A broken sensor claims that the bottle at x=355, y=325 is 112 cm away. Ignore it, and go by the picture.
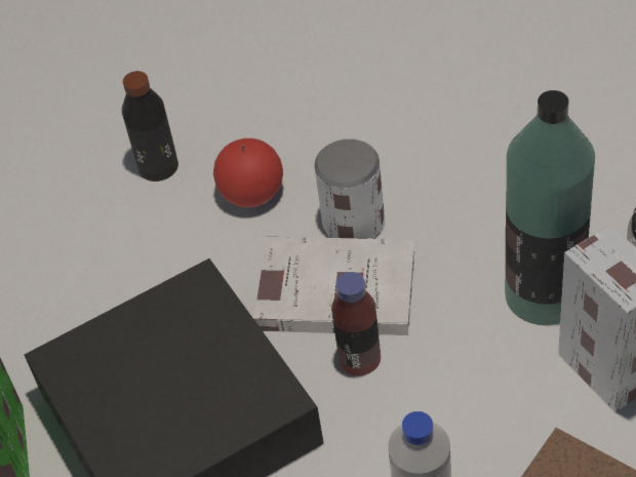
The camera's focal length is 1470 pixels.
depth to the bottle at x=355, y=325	153 cm
